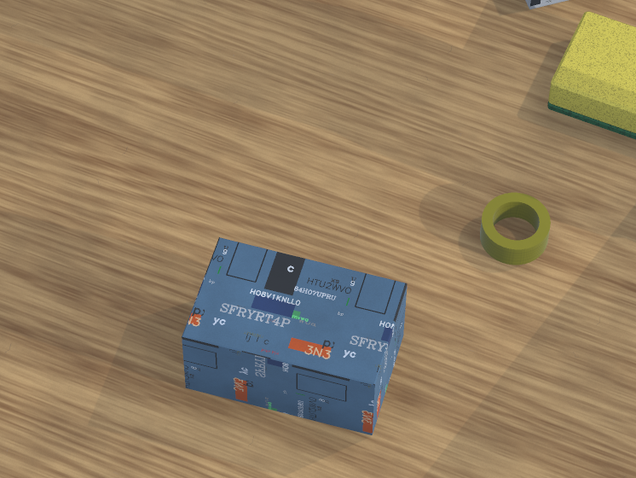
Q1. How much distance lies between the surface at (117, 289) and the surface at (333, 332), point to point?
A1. 0.18 metres.

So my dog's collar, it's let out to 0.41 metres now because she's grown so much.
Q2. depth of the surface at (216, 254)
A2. 1.52 metres.

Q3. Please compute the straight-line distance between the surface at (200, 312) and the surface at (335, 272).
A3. 0.09 metres.

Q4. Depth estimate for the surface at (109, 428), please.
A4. 1.52 metres.

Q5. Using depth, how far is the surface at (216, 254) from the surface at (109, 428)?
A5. 0.13 metres.

